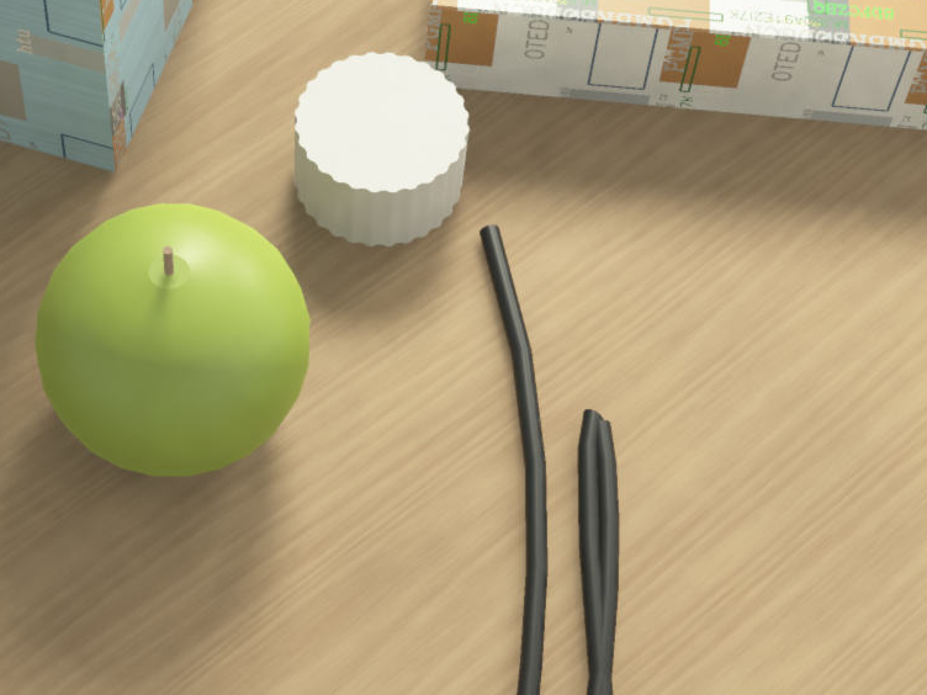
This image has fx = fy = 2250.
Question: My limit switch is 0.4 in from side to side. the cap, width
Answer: Roughly 2 in.

